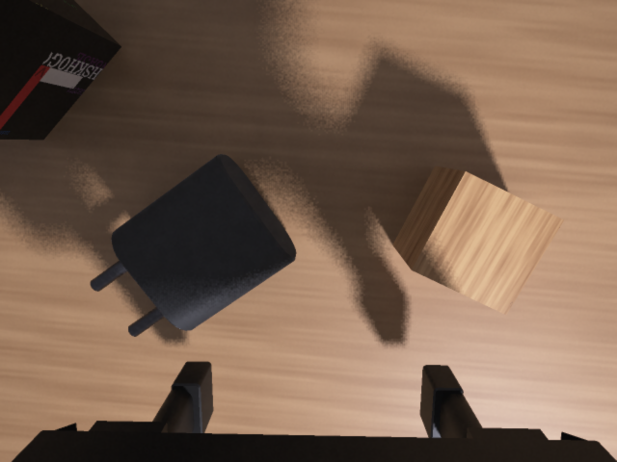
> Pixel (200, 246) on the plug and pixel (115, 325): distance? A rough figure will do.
0.06m
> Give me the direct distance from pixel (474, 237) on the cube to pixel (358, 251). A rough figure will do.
0.04m
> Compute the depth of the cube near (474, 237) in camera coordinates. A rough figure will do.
0.12m
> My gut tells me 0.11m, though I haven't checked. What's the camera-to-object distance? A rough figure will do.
0.12m
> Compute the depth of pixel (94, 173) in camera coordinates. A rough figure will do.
0.14m
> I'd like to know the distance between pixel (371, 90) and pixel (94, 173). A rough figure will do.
0.1m
